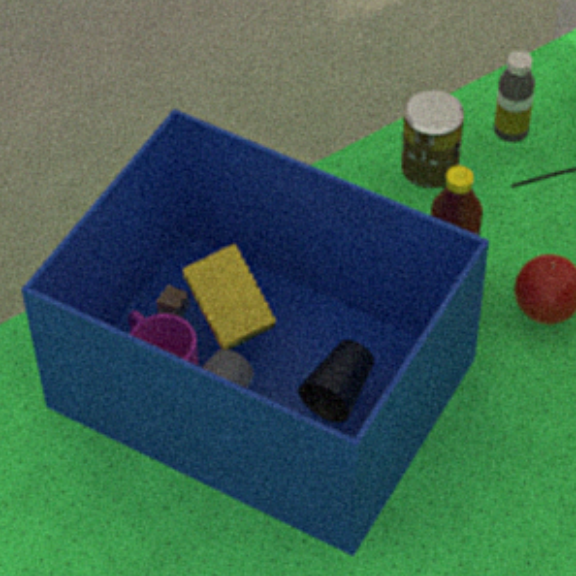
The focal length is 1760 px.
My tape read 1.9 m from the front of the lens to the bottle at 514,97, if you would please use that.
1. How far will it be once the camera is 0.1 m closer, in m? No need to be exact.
1.8
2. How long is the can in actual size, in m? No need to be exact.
0.1
